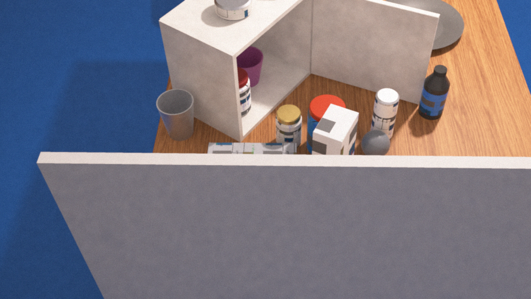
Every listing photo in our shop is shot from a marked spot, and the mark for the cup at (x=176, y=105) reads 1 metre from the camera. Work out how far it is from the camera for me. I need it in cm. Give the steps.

Depth: about 100.0 cm (from the question)
So the depth is 100.0 cm.
